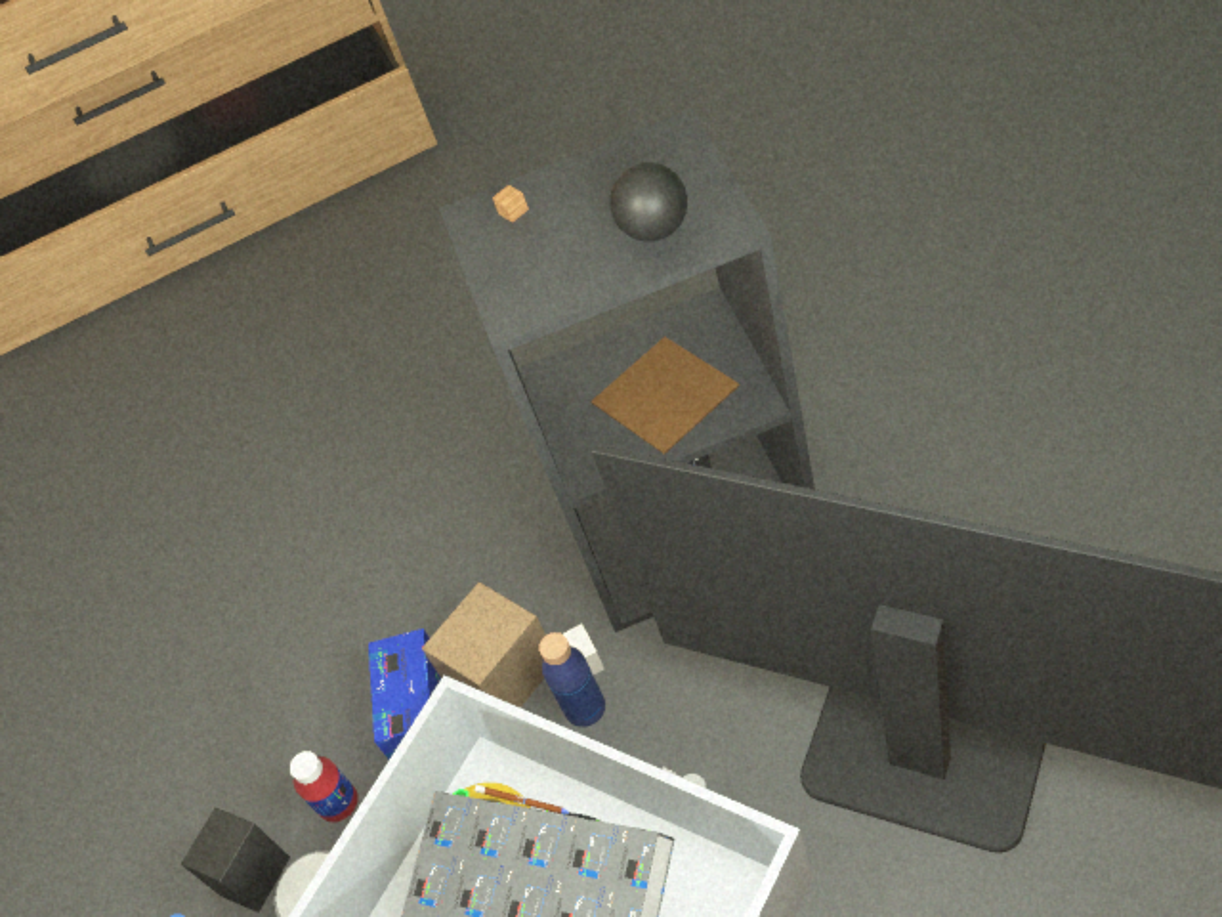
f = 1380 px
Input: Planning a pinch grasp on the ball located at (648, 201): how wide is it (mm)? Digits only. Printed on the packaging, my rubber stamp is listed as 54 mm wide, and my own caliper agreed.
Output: 64
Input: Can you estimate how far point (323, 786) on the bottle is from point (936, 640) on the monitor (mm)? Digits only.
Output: 661
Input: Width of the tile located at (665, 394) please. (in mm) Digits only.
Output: 106
